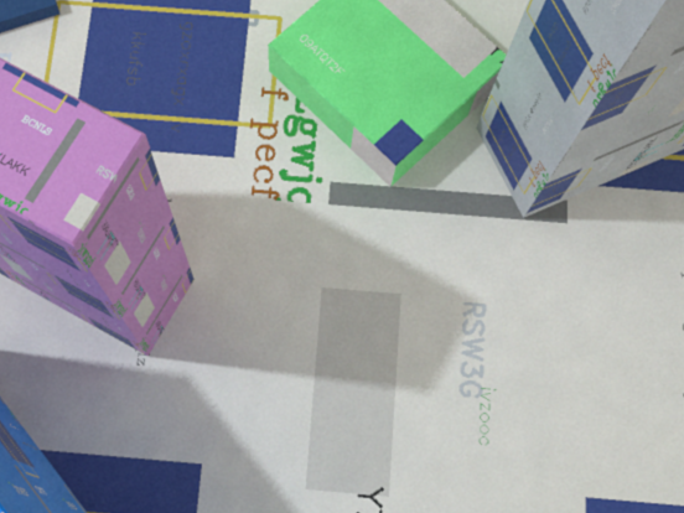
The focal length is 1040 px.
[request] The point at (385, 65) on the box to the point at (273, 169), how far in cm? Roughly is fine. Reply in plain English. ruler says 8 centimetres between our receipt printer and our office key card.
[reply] Around 7 centimetres, point to point.
